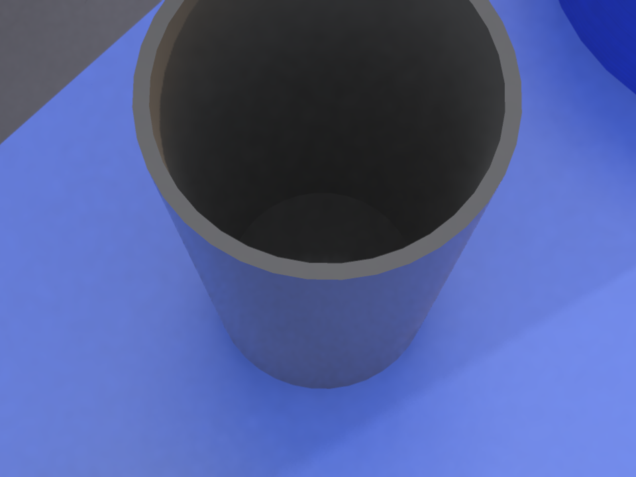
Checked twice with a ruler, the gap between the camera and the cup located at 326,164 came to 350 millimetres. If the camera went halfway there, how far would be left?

175 millimetres

